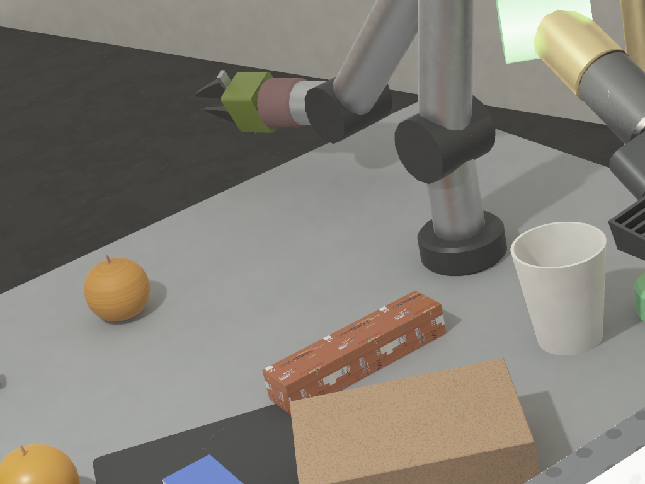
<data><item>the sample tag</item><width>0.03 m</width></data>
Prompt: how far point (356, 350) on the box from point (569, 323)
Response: Roughly 0.21 m.

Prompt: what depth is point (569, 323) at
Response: Roughly 1.38 m.

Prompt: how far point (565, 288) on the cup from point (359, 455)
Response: Roughly 0.28 m.

